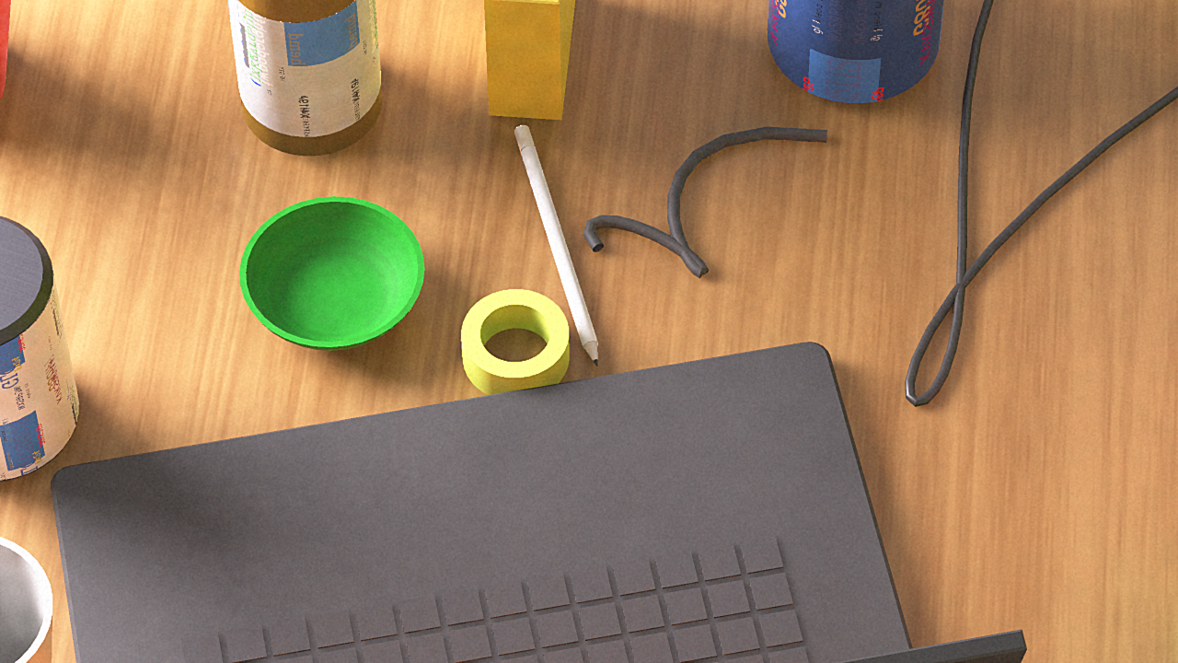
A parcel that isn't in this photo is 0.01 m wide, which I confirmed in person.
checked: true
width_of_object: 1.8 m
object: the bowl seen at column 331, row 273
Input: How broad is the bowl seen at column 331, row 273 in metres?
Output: I think there's been a mix-up: it looks like 0.08 m, not 1.8 m.
